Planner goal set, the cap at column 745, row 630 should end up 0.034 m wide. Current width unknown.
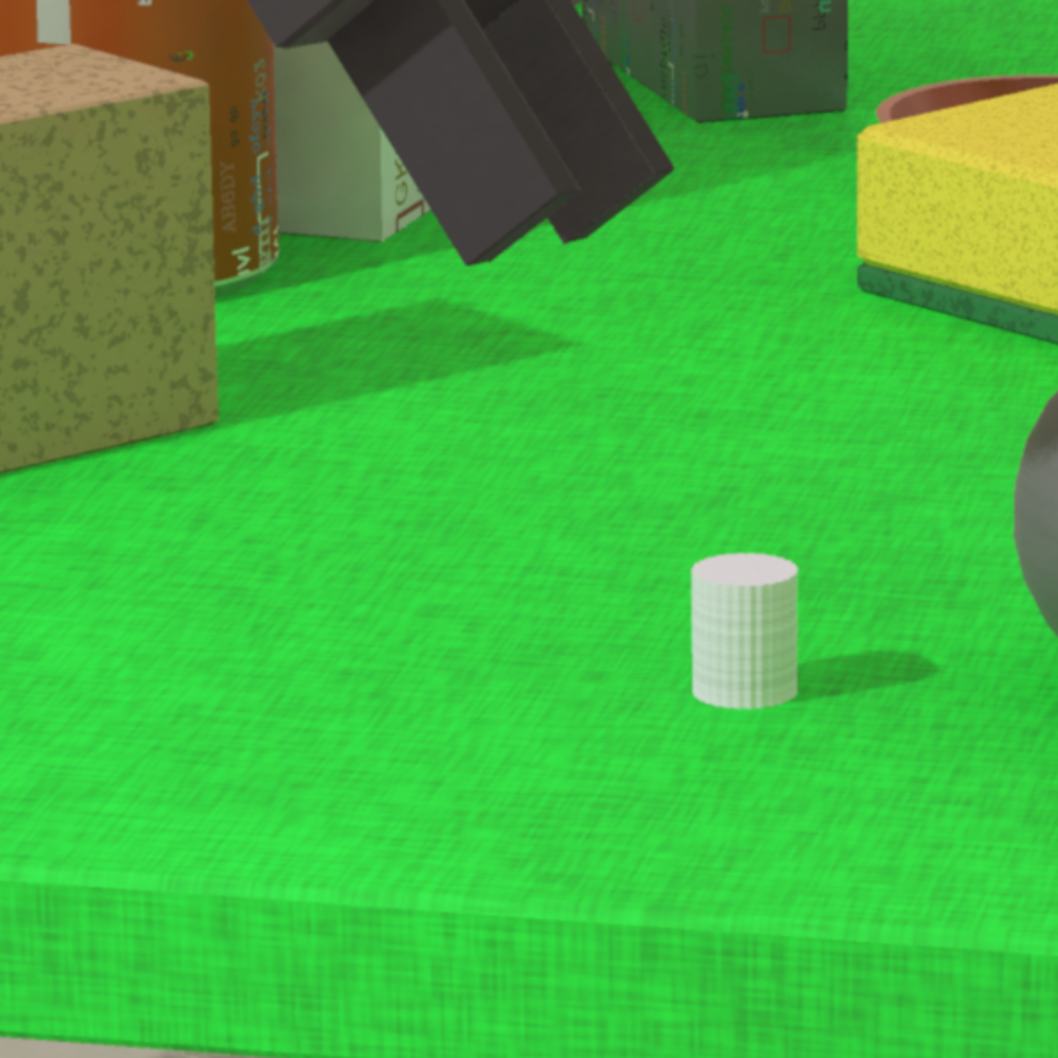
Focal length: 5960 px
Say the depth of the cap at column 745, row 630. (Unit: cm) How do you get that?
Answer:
Real size ~ 1.8 cm
Endpoints: (693, 631), (796, 631)
Apparent size = 796 - 693 = 103 px
Depth = focal length * real size / apparent size = 5960 * 1.8 / 103 = 104.2 cm
